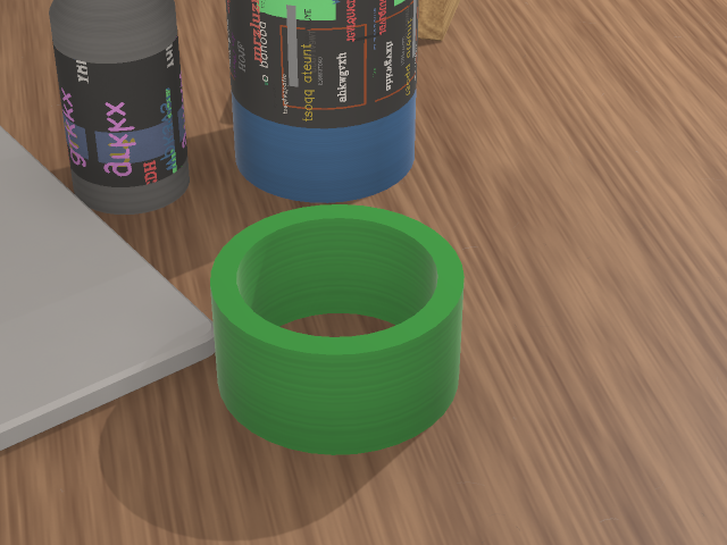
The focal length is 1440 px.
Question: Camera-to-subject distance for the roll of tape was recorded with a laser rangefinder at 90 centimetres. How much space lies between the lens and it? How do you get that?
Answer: Distance = 90.0 cm, as given
So the depth is 90.0 cm.
